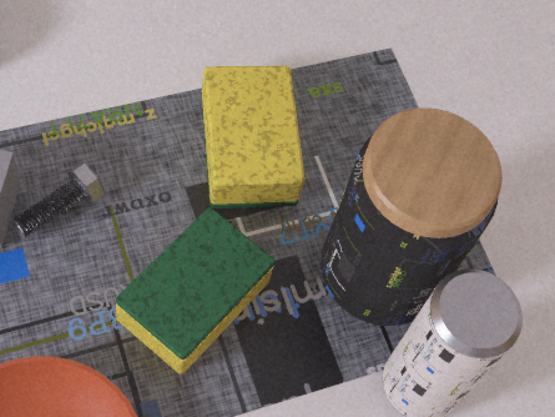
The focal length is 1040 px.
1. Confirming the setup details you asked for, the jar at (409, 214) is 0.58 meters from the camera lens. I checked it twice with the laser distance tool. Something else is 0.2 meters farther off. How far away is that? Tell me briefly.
That comes to 0.78 meters.
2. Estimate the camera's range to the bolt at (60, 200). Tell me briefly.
In camera coordinates, the bolt at (60, 200) has a depth of 0.7 meters.
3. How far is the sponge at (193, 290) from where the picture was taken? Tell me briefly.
In camera coordinates, the sponge at (193, 290) has a depth of 0.67 meters.
